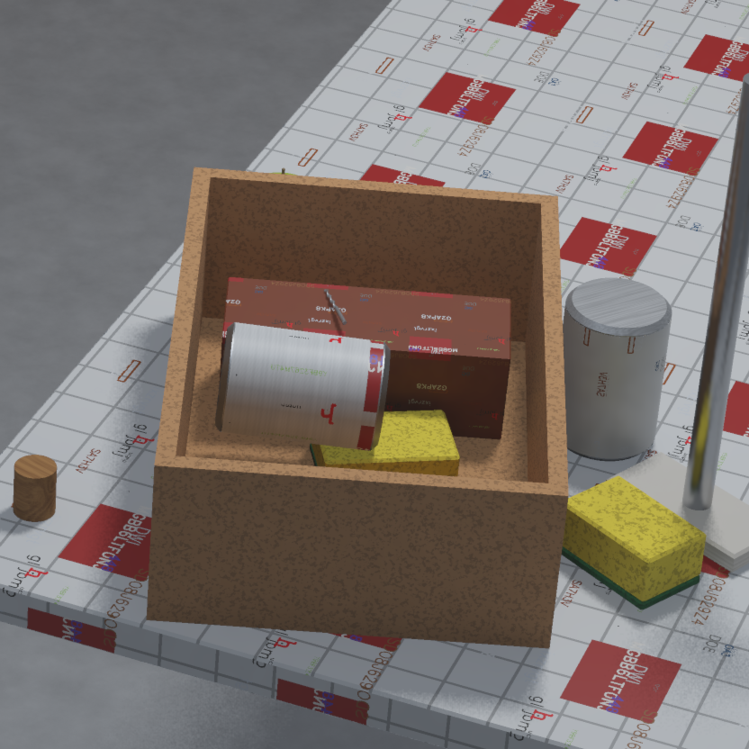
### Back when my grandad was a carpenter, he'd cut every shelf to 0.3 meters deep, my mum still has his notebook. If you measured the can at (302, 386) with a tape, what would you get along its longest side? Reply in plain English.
0.11 meters end to end.

